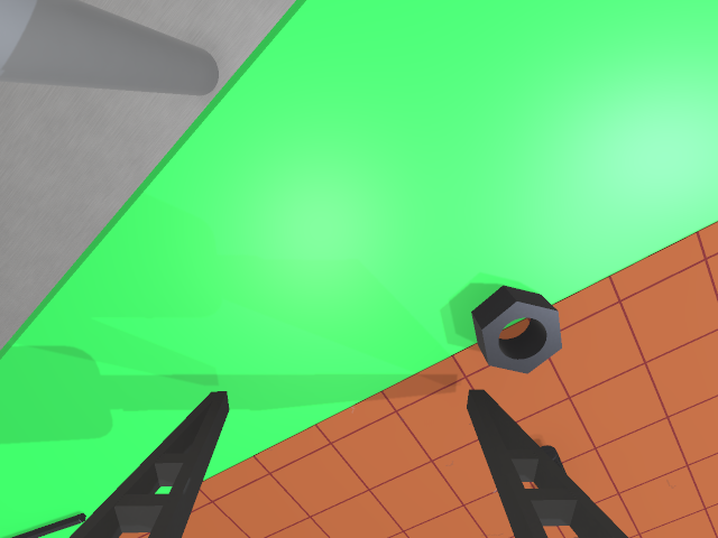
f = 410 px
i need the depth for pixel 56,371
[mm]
~119 mm
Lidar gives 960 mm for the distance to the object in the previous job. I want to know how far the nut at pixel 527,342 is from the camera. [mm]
~112 mm
